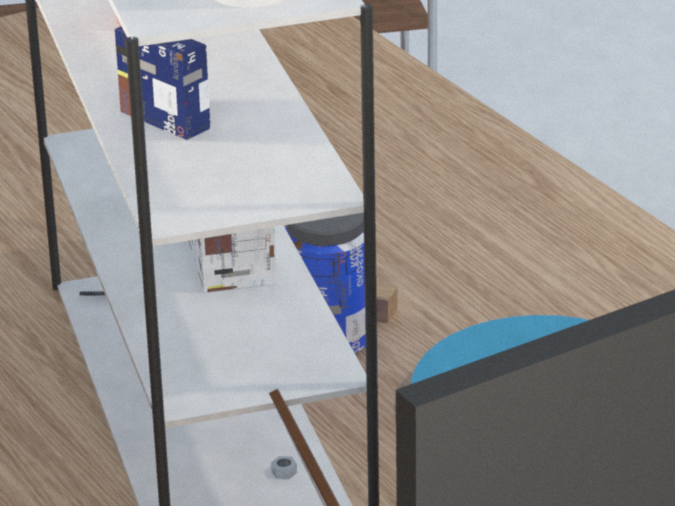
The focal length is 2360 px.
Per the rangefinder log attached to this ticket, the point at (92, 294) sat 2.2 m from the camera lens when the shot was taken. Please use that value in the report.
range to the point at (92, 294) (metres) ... 2.2
